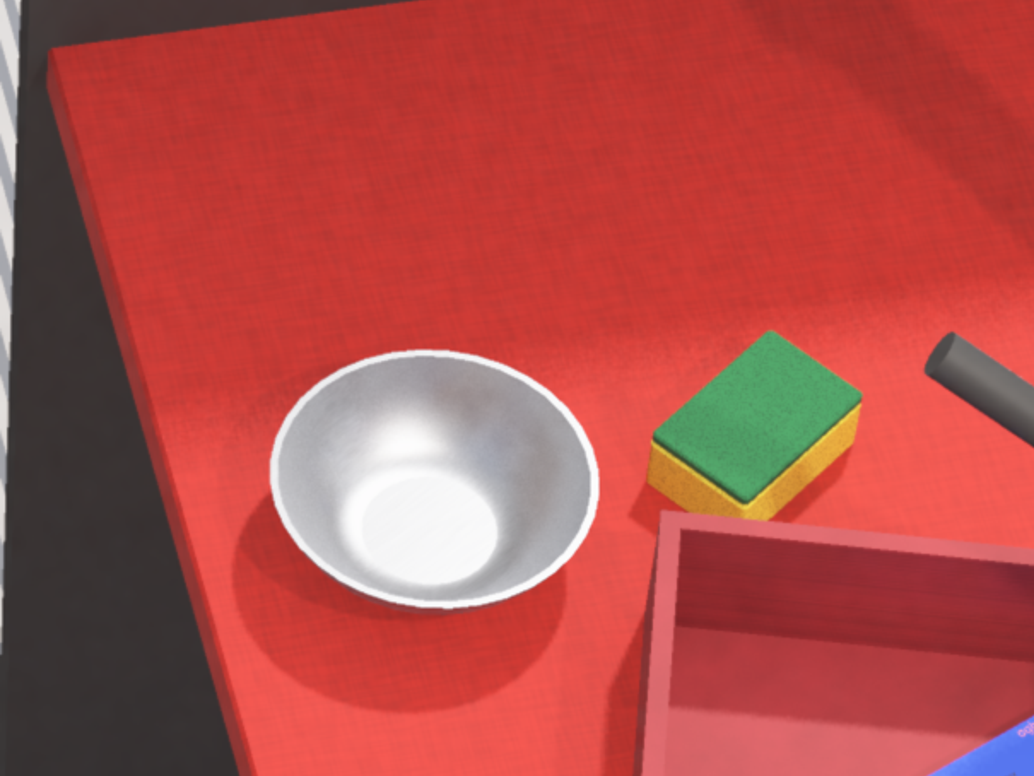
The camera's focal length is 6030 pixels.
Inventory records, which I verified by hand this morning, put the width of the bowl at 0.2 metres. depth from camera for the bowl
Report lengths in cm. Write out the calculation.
Physical size = 20.0 cm, as given
Edge pixels: (272, 482), (597, 482)
Apparent size = 597 - 272 = 325 px
Depth = focal length * physical size / apparent size = 6030 * 20.0 / 325 = 371.1 cm
